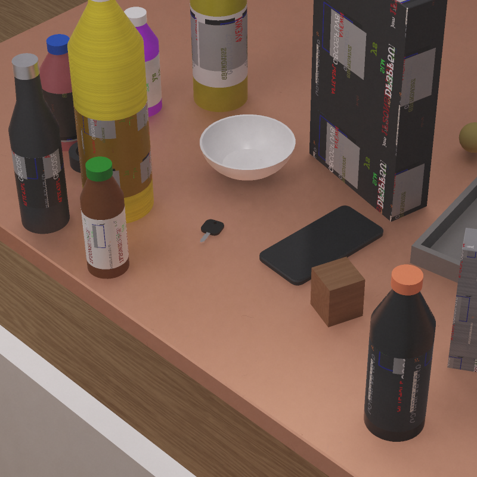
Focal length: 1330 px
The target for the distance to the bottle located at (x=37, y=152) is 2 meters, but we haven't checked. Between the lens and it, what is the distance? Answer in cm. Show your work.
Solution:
Real size: about 5.8 cm
Endpoints: (11, 146), (60, 139)
Size in the image = sqrt((60 - 11)^2 + (146 - 139)^2) = 49 px
Depth = focal length * real size / size in the image = 1330 * 5.8 / 49 = 157.4 cm
